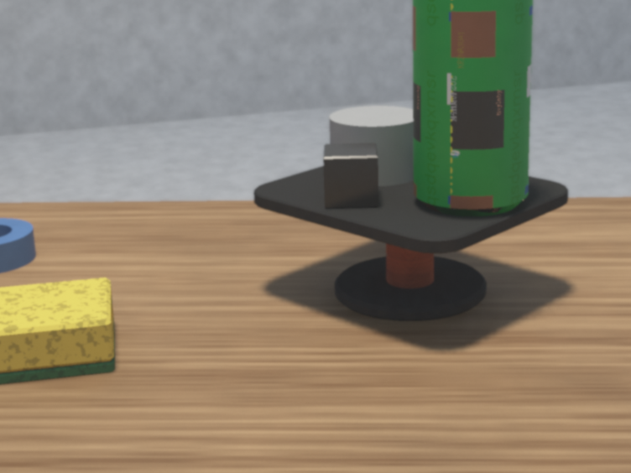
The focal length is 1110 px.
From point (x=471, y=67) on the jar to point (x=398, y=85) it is 141.5 inches.
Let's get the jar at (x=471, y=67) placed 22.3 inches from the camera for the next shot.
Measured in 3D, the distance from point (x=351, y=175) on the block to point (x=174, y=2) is 131.3 inches.
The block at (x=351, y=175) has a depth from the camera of 23.3 inches.
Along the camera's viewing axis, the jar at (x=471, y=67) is 21.6 inches out.
